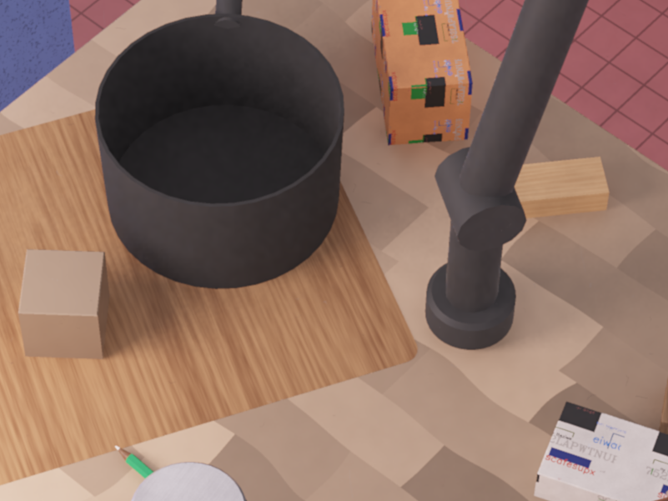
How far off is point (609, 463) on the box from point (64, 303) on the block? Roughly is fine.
It's about 0.4 meters.

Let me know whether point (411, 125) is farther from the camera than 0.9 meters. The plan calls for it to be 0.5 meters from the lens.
yes

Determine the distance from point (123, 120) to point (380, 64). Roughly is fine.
Close to 0.2 meters.

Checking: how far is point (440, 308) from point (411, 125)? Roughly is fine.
0.2 meters

